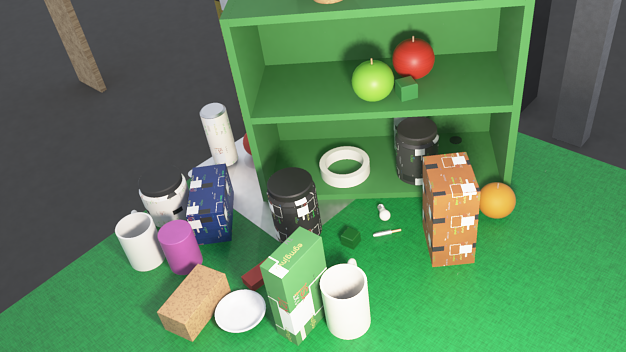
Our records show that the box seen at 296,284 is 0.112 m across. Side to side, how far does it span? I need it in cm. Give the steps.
True size = 11.2 cm, as given
There's nothing to calculate: the width is 11.2 cm.
